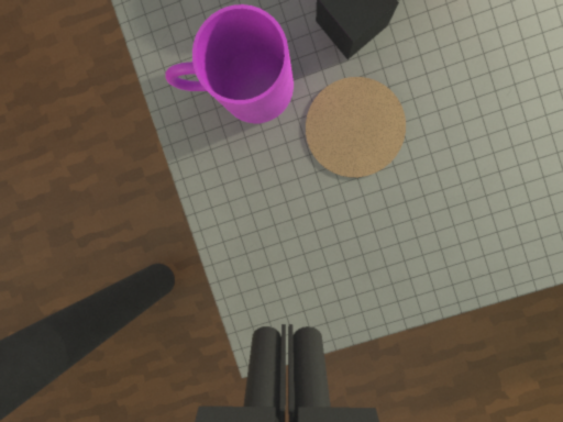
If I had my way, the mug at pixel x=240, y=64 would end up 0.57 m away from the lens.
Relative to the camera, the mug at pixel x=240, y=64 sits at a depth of 0.41 m.
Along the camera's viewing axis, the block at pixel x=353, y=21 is 0.35 m out.
